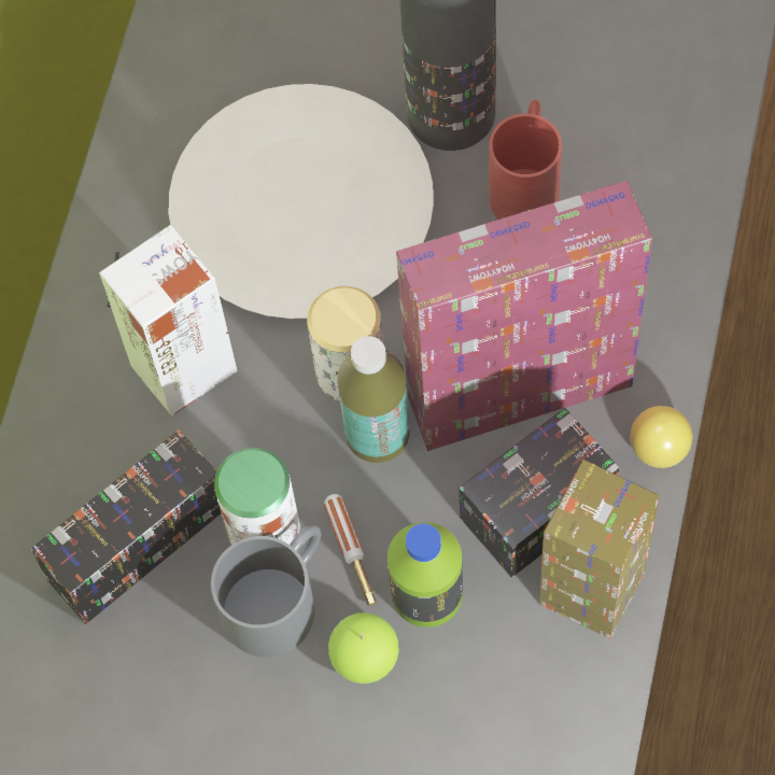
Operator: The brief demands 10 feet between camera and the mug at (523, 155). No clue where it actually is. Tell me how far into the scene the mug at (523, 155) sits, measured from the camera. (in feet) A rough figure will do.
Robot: 7 feet
